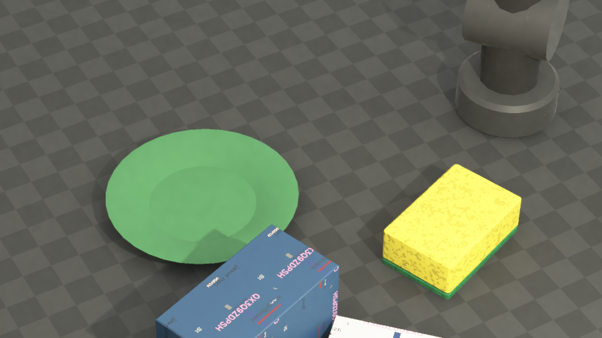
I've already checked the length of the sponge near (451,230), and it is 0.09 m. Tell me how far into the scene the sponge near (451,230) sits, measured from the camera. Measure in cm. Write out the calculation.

Physical size = 9.0 cm (from the question)
Edges: (404, 276), (496, 185)
Size in the image = √((496 − 404)² + (276 − 185)²) = 129 px
Focal length ≈ 1710 px
Depth = focal length × physical size / size in the image = 1710 × 9.0 / 129 = 119.3 cm
